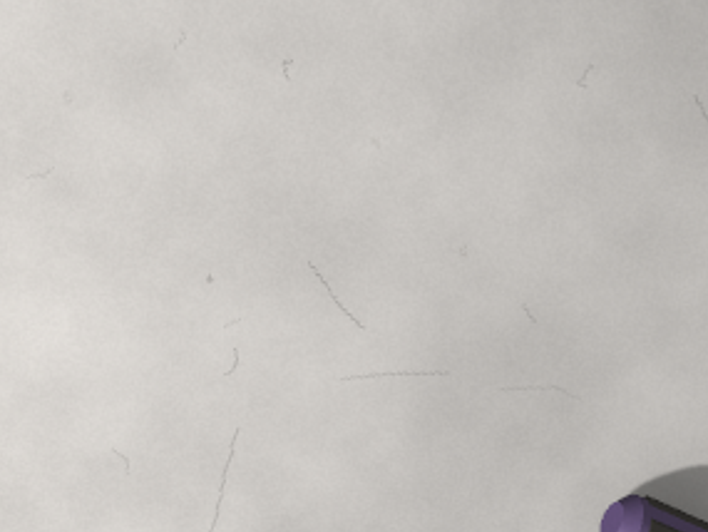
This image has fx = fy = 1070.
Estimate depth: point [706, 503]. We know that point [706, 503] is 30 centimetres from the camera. 30 centimetres
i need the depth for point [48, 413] 28.4 centimetres
